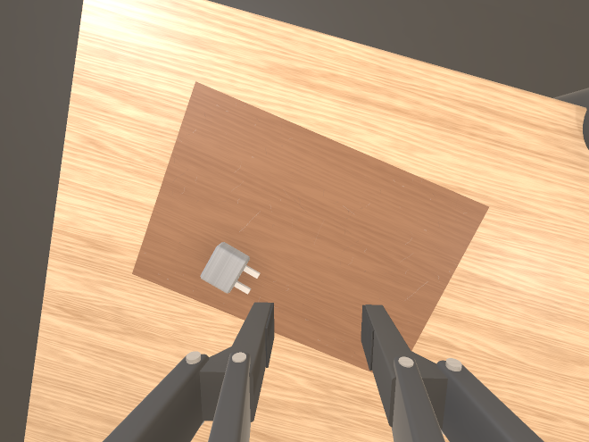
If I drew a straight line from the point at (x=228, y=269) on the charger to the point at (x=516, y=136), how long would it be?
13.4 inches.
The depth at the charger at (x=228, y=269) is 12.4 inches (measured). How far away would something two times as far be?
24.8 inches.
